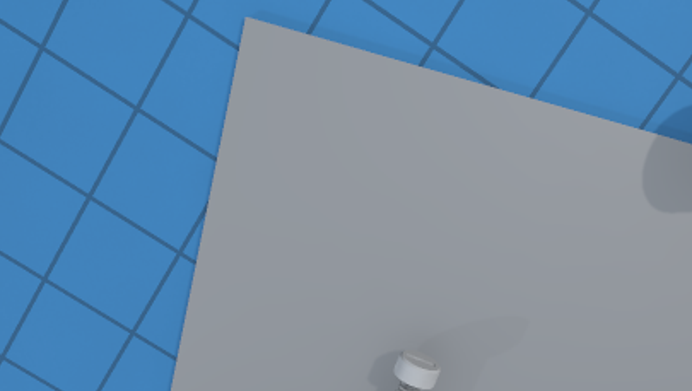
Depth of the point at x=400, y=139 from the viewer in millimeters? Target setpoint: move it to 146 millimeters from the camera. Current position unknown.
150 millimeters
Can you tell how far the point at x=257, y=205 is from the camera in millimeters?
157 millimeters
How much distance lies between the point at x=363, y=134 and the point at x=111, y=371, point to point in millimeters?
80 millimeters
